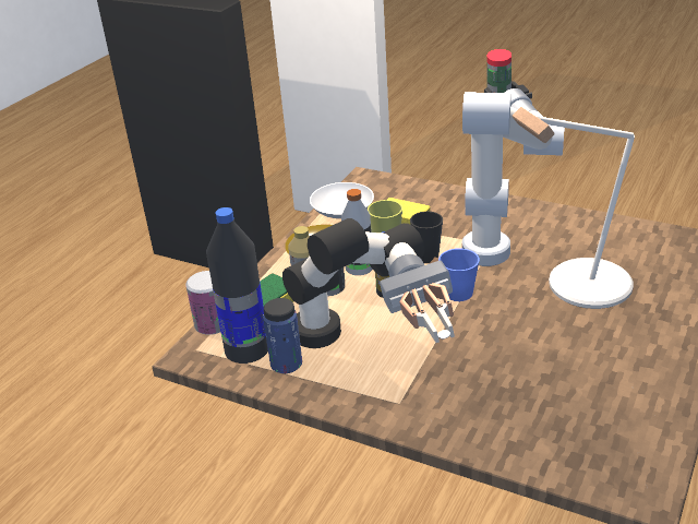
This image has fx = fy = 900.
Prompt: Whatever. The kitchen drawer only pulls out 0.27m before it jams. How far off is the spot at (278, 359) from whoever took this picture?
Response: 1.66m

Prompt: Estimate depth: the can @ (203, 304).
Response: 1.75m

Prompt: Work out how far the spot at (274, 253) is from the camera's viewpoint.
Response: 2.04m

